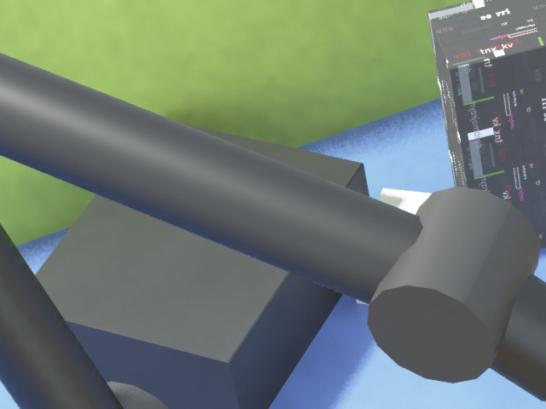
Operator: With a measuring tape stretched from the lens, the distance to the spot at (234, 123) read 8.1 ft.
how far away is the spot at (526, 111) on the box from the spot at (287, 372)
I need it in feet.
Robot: approx. 1 ft
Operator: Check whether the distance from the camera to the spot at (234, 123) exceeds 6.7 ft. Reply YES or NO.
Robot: YES
